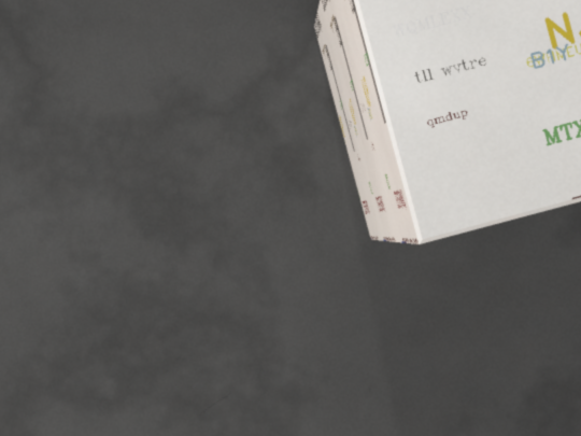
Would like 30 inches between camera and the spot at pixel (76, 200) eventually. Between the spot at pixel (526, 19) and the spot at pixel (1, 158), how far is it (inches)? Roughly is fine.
approx. 10 inches
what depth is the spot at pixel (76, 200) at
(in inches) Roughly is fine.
approx. 26 inches
